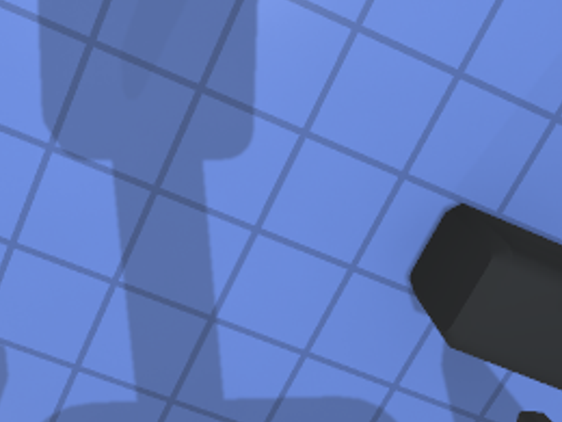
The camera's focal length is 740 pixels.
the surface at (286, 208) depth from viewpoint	17.8 centimeters
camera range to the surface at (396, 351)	19.6 centimeters
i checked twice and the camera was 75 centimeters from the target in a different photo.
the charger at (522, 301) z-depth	15.7 centimeters
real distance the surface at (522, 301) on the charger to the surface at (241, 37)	8.1 centimeters
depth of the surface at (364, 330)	19.3 centimeters
